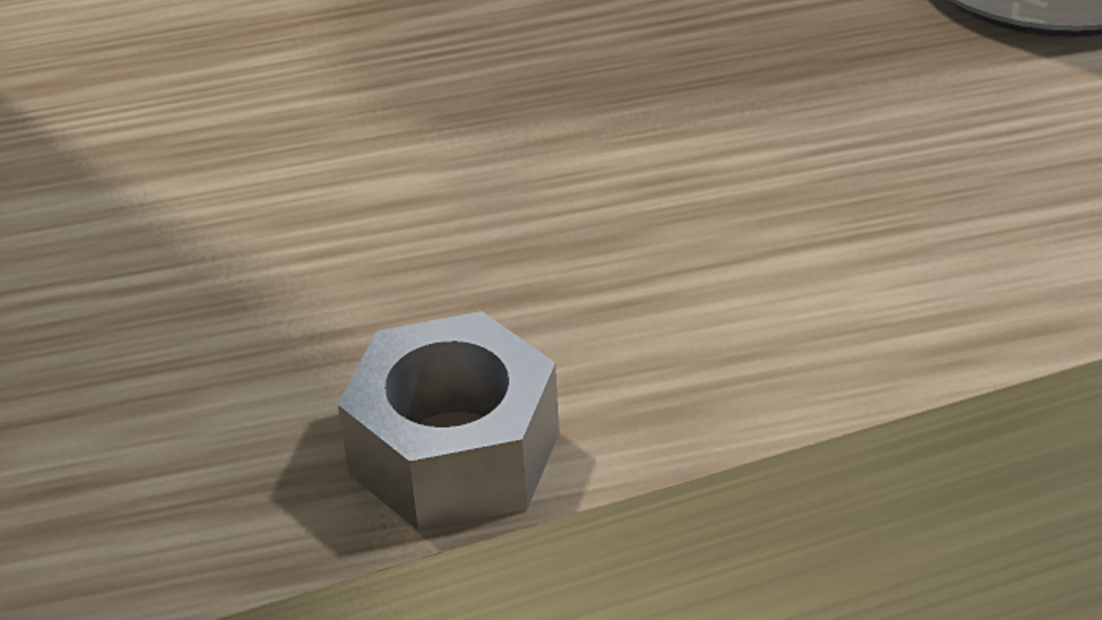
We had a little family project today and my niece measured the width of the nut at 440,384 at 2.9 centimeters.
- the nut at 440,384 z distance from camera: 28.5 centimeters
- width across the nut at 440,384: 2.9 centimeters
